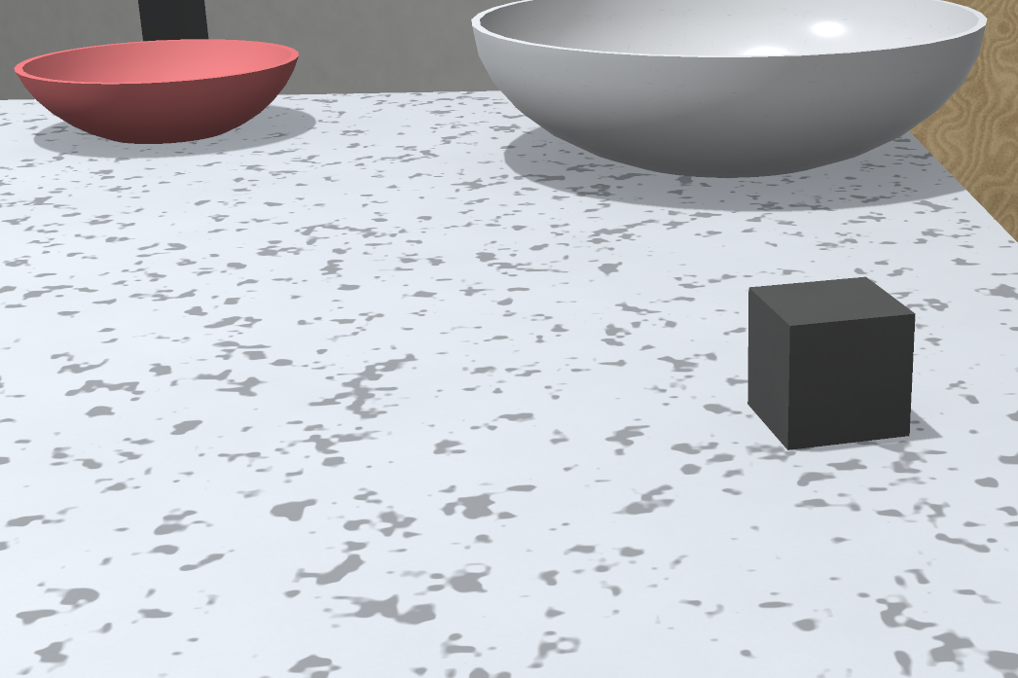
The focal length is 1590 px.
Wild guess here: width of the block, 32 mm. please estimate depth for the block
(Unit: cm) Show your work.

Real size ≈ 3.7 cm
Edge pixels: (748, 363), (912, 363)
Size in the image = 912 - 748 = 164 px
Depth = focal length * real size / size in the image = 1590 * 3.7 / 164 = 35.9 cm
